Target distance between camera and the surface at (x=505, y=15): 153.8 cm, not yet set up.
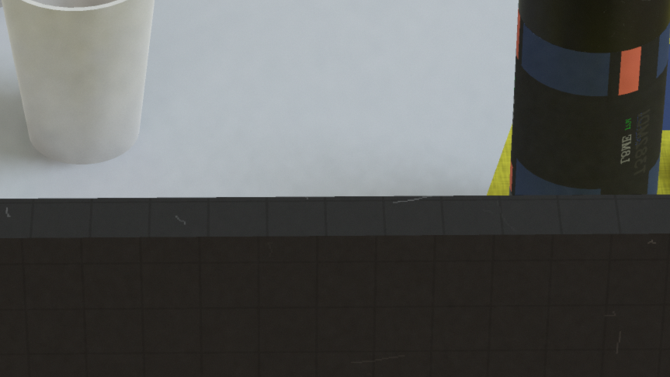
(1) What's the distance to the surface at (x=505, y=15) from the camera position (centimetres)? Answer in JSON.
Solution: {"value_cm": 202.8}
